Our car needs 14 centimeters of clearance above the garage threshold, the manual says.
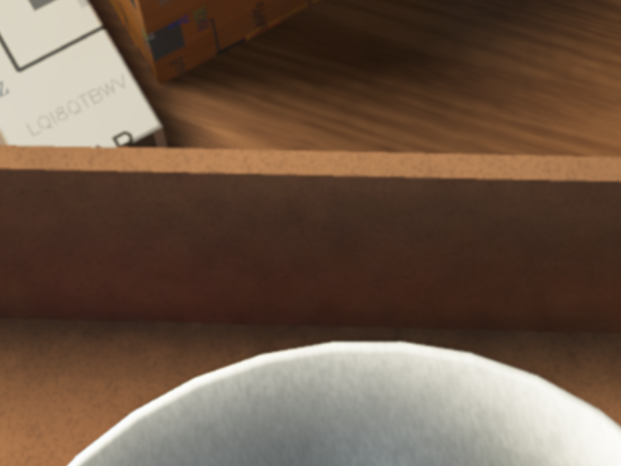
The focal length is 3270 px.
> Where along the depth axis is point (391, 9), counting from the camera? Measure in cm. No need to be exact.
105 centimeters
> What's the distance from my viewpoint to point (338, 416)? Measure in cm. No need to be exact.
90 centimeters
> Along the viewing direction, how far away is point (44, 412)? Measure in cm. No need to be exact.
100 centimeters
